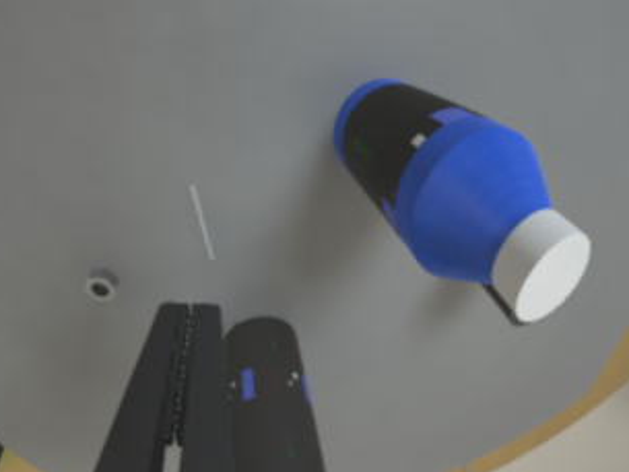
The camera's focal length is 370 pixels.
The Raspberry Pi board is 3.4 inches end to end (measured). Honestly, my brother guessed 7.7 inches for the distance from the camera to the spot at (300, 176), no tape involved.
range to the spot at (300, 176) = 7.8 inches
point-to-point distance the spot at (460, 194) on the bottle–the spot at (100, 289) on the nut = 8.3 inches
